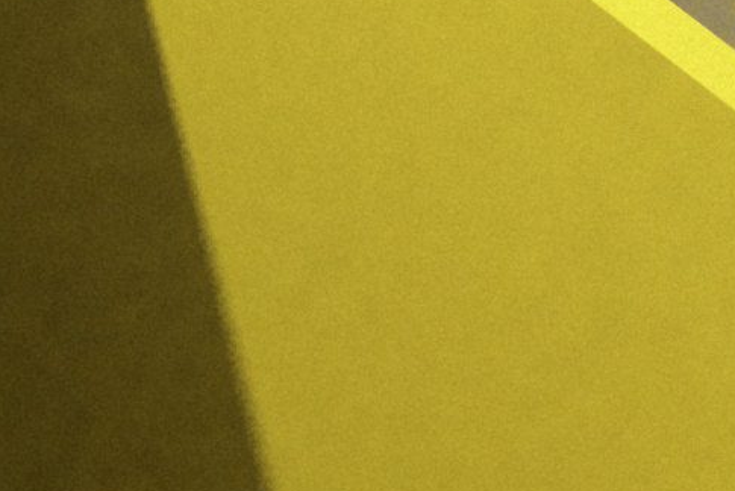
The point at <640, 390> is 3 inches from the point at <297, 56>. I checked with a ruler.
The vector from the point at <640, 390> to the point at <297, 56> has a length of 3 inches.
